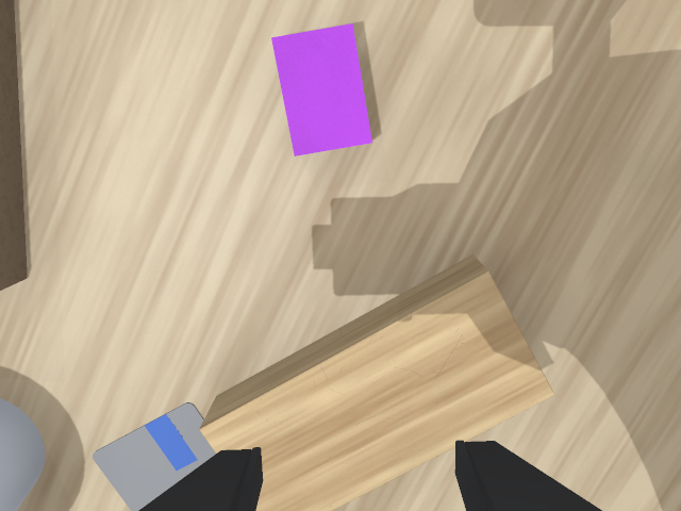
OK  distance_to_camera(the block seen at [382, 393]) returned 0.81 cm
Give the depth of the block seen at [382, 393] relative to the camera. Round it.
0.81 cm can't be right. It looks like about 23 cm.
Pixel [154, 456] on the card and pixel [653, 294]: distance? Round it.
~24 cm
